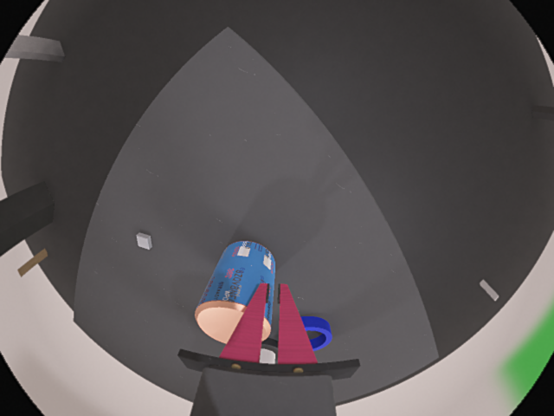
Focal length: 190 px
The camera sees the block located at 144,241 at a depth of 24.1 centimetres.
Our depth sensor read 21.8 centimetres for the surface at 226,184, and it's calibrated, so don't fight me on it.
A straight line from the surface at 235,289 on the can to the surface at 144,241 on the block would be 18.5 centimetres long.
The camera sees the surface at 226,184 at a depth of 21.8 centimetres.
